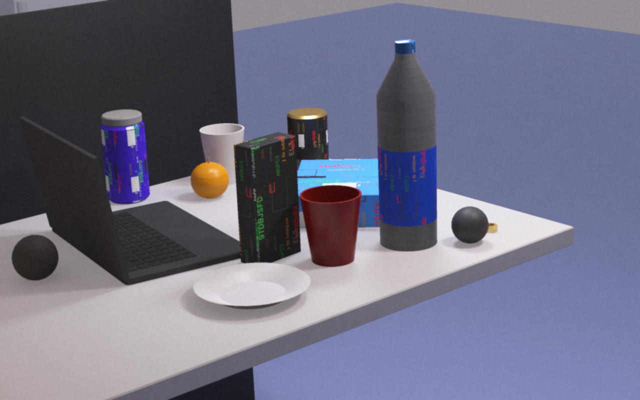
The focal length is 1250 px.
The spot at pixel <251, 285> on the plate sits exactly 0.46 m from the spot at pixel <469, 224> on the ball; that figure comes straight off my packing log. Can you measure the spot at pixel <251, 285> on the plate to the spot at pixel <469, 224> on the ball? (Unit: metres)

I get 0.46 m.

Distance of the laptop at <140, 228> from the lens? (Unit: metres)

The depth is 2.63 m.

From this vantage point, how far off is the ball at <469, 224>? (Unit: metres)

The depth is 2.47 m.

